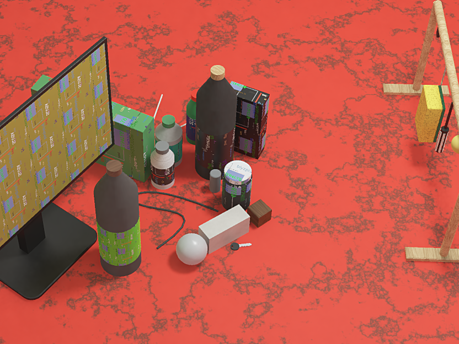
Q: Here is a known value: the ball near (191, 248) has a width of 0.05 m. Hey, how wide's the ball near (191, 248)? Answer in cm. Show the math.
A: True size = 5.0 cm (given)
Answer: 5.0 cm
